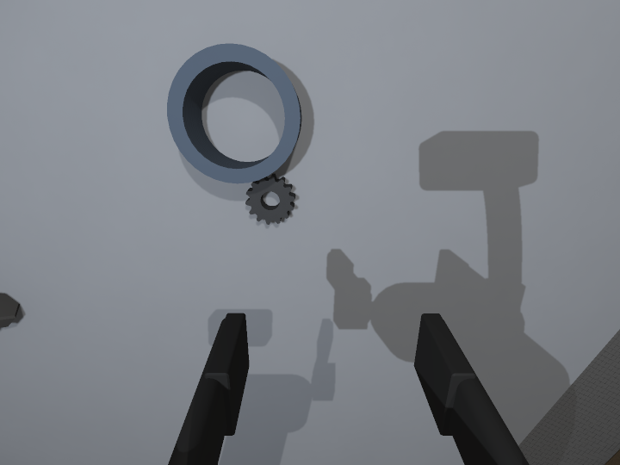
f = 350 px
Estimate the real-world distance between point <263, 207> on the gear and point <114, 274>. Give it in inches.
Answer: 6.8 inches
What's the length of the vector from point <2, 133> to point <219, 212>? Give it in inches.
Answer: 7.9 inches
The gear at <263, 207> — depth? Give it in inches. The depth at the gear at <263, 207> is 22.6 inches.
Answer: 22.6 inches
